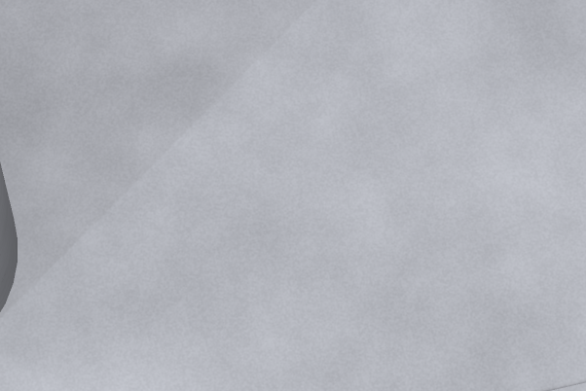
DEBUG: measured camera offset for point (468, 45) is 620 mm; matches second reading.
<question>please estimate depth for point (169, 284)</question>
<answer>604 mm</answer>
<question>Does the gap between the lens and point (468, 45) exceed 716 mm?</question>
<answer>nope</answer>
